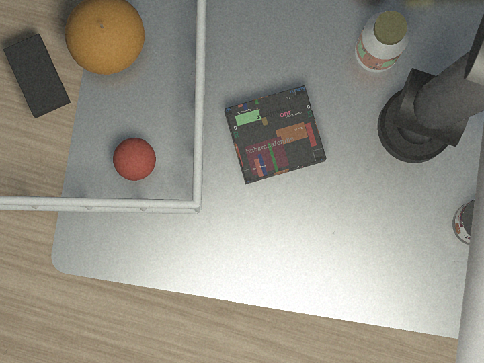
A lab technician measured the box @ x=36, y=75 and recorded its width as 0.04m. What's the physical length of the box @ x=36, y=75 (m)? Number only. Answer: 0.08
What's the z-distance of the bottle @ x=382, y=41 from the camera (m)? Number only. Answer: 1.45
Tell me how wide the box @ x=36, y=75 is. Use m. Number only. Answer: 0.04
